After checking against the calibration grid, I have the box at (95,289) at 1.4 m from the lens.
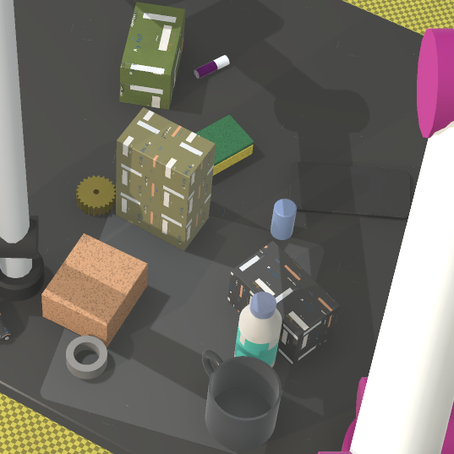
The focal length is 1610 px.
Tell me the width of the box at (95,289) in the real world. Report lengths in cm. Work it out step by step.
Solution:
Distance ≈ 140.0 cm (from the question)
Endpoints: (58, 271), (132, 308)
Apparent span = √((132 - 58)² + (308 - 271)²) = 83 px
Actual span = distance · apparent span / focal length = 140.0 · 83 / 1610 = 7.2 cm
